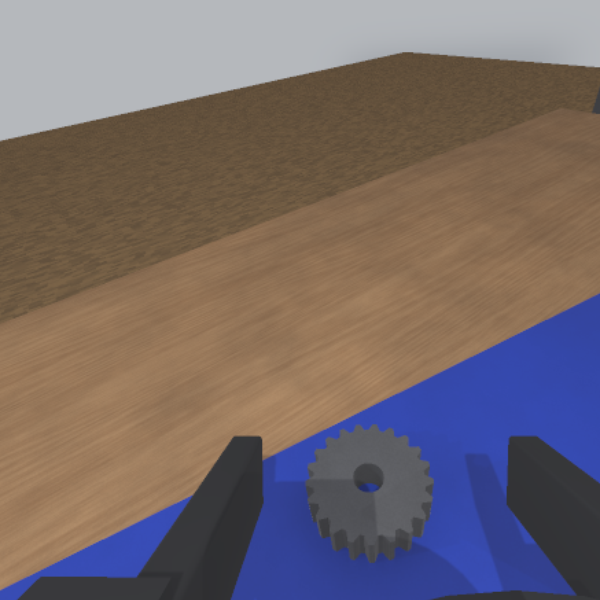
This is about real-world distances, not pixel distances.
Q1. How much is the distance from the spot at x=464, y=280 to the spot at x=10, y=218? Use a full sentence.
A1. Measured point to point, the spot at x=464, y=280 and the spot at x=10, y=218 are 259.2 centimetres apart.

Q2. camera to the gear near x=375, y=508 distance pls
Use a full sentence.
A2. The range from the camera to the gear near x=375, y=508 is 14.4 centimetres.

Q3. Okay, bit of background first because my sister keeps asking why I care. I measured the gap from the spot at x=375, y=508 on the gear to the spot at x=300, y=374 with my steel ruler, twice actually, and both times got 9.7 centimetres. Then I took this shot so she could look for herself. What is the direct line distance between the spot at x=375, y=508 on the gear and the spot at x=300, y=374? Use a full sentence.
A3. The spot at x=375, y=508 on the gear and the spot at x=300, y=374 are 9.7 centimetres apart.

